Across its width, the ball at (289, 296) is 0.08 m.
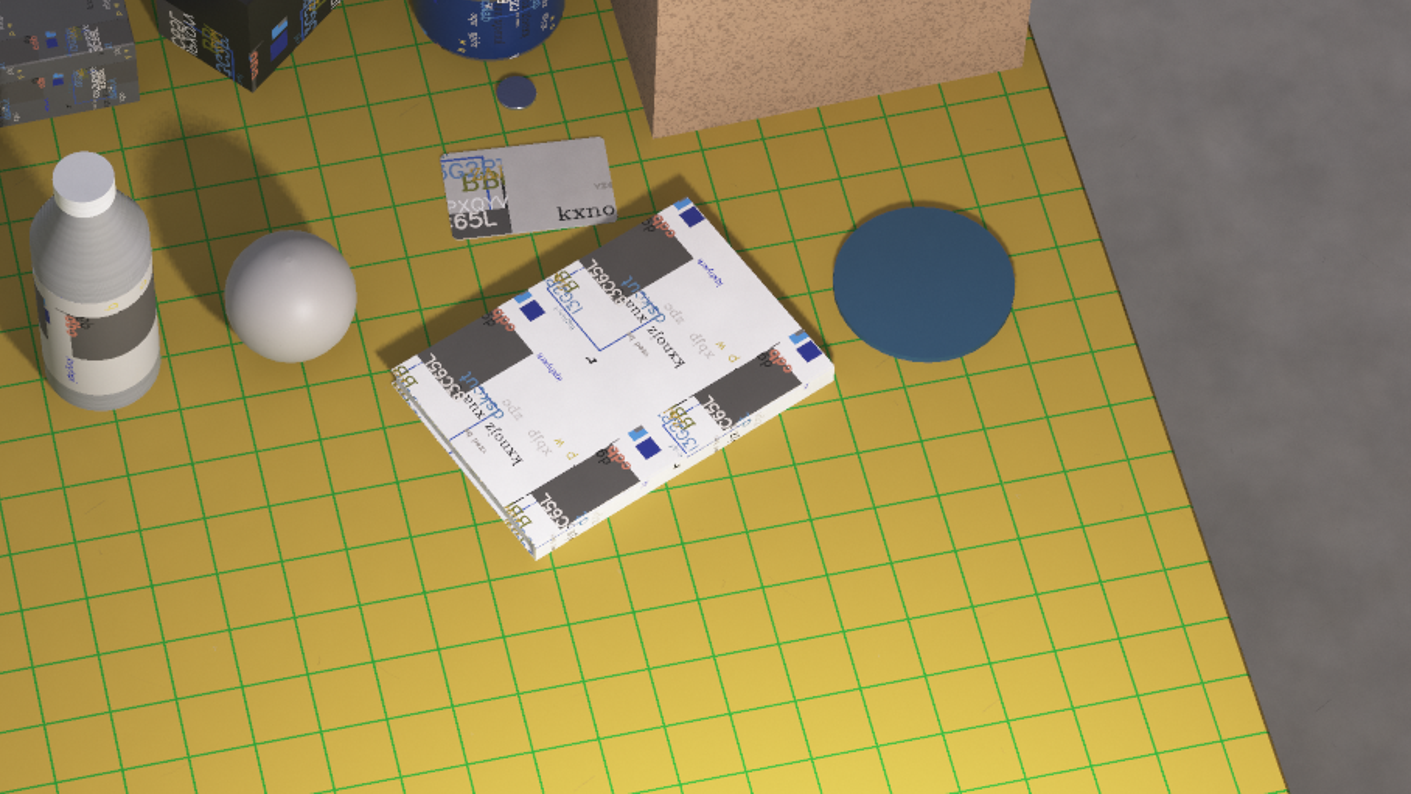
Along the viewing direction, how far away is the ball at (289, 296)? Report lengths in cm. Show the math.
Physical size ≈ 8.0 cm (from the question)
Edges: (226, 296), (355, 296)
Size in the image = 355 - 226 = 129 px
Focal length ≈ 5730 px
Depth = focal length × physical size / size in the image = 5730 × 8.0 / 129 = 355.3 cm
